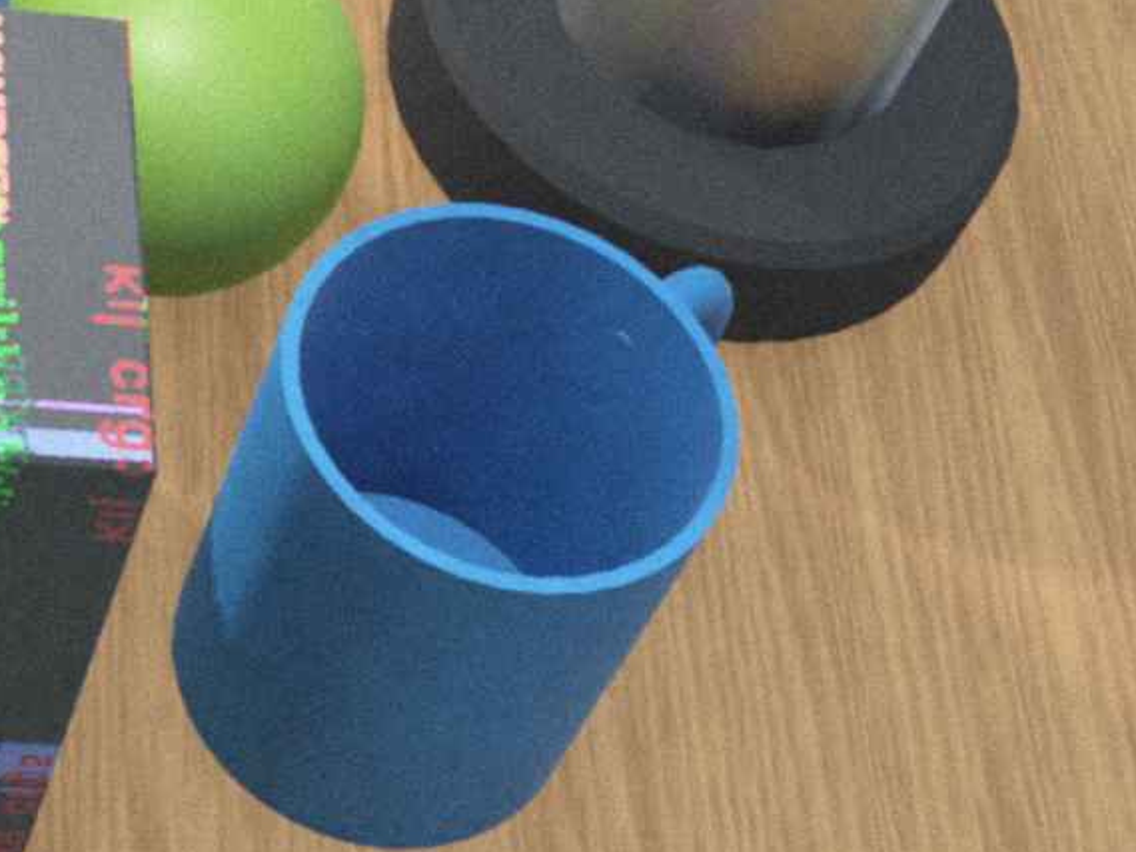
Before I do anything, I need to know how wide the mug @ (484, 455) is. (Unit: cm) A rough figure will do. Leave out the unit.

8

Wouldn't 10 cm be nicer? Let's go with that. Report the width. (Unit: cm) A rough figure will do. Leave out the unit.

8

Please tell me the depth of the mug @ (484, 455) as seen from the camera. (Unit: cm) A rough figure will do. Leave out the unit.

60

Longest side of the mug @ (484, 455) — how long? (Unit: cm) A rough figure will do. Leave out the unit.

12

